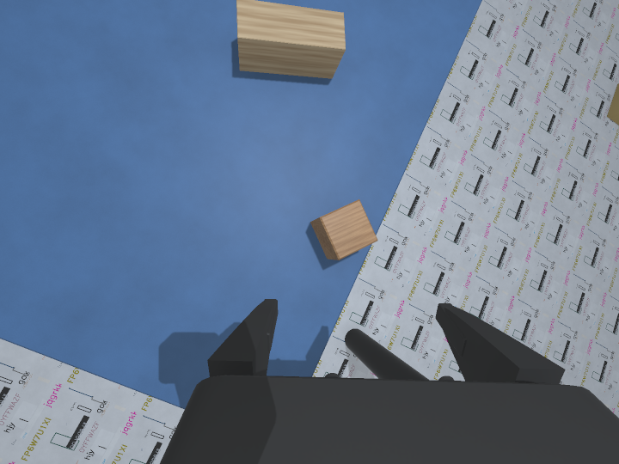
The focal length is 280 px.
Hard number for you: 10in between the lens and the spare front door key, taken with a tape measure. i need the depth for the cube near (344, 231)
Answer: Approximately 10.4in
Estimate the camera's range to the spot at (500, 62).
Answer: Approximately 56.1in
